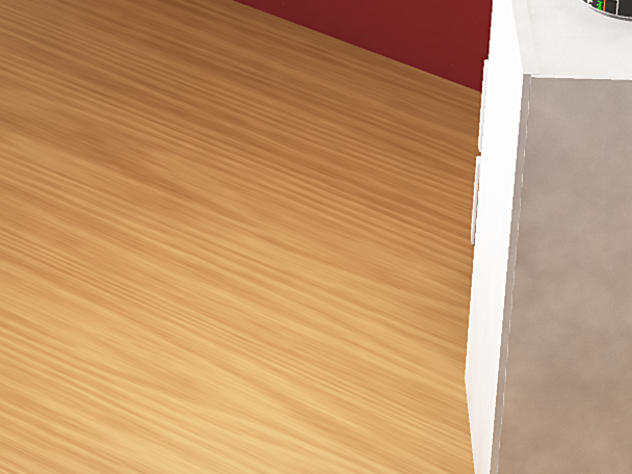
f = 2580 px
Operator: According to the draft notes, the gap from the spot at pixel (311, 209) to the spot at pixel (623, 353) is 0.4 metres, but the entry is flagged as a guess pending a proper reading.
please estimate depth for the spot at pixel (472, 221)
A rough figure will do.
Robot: Maybe 2.2 metres.
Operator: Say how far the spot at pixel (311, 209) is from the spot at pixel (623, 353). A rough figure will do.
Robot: They're about 0.6 metres apart.
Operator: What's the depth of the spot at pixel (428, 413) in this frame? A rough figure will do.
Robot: Approximately 2 metres.
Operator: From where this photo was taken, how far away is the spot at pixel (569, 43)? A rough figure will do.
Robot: The depth is 1.7 metres.
